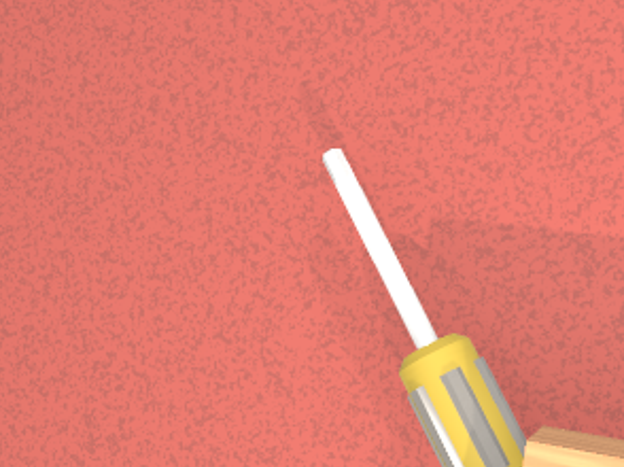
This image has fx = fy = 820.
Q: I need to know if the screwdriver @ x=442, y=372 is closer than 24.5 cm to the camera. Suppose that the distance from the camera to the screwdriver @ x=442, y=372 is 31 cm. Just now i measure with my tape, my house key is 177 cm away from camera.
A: nope
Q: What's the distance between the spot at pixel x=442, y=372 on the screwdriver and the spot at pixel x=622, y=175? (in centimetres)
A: 11
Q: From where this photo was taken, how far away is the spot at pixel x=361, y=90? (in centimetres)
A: 37.4
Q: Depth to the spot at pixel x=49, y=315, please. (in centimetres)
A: 42
